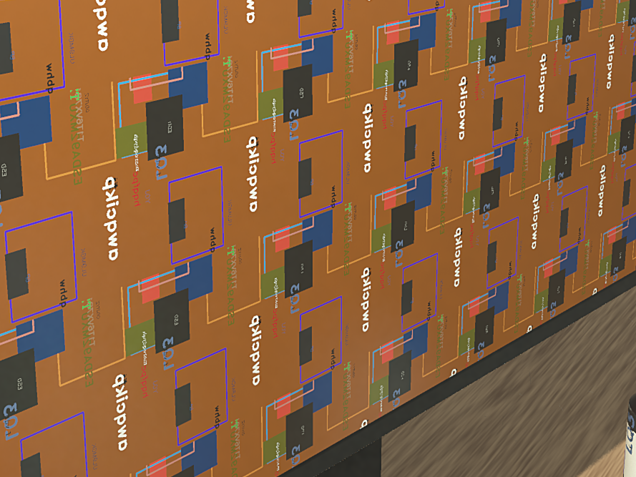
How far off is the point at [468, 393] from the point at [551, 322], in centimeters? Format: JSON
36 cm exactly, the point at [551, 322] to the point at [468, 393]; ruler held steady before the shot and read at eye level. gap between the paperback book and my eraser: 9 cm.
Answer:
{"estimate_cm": 36}
